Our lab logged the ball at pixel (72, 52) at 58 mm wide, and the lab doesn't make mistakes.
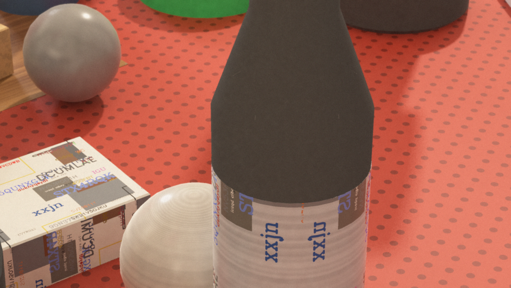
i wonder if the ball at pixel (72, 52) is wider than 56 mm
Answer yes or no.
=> Yes.
